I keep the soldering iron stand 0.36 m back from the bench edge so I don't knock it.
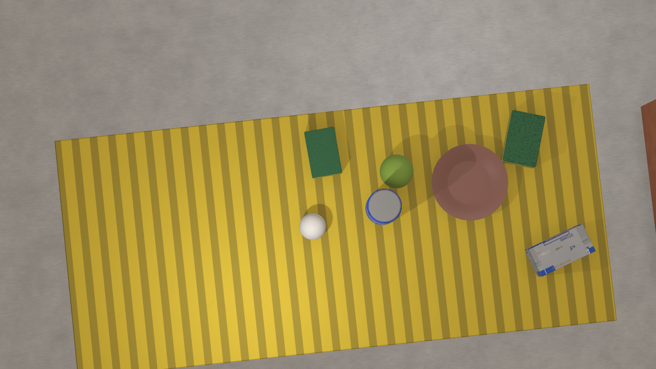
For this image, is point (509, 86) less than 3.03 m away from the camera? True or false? False
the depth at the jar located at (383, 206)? Seen from the camera, the jar located at (383, 206) lies at a depth of 3.13 m.
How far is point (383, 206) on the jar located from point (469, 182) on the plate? From point (383, 206) on the jar to point (469, 182) on the plate it is 0.24 m.
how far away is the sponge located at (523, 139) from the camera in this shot The distance from the camera to the sponge located at (523, 139) is 3.24 m.
